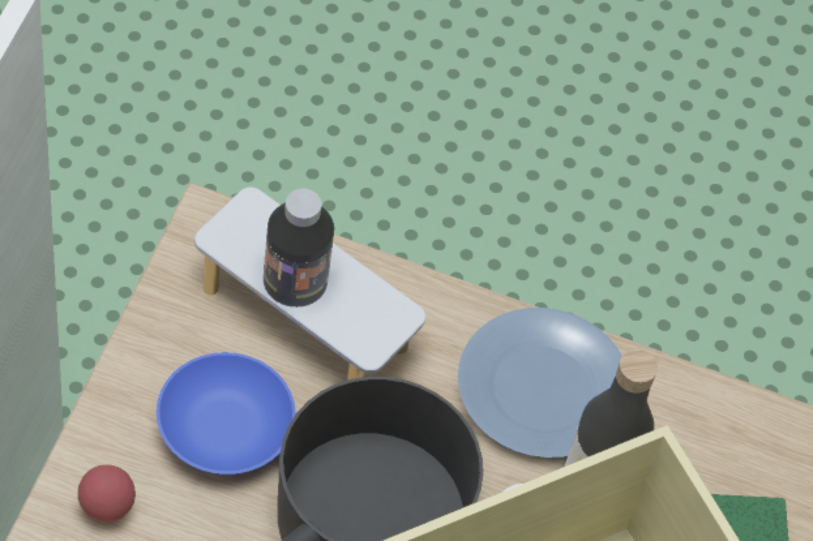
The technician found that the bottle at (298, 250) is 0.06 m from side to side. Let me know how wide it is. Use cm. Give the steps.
True size ≈ 6.0 cm (your figure)
There's nothing to calculate: the width is 6.0 cm.
